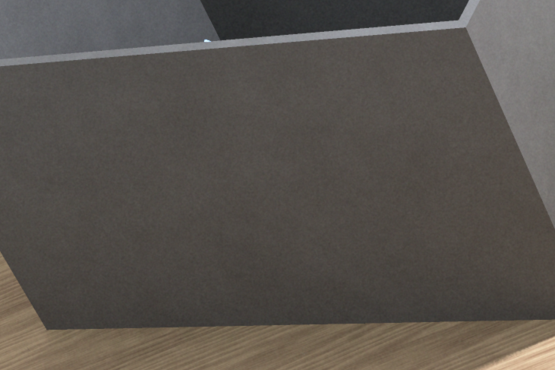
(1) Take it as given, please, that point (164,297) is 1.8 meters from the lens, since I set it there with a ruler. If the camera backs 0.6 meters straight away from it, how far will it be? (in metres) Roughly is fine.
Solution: 2.4
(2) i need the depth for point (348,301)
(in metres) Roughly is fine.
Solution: 1.7
